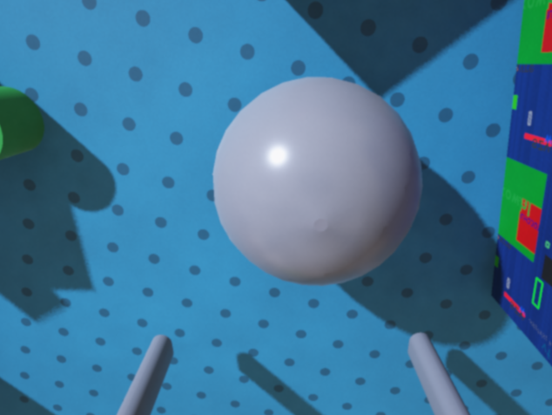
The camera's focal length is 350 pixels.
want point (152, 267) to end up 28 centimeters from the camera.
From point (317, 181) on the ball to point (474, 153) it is 8.7 centimeters.
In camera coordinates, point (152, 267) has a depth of 15.8 centimeters.
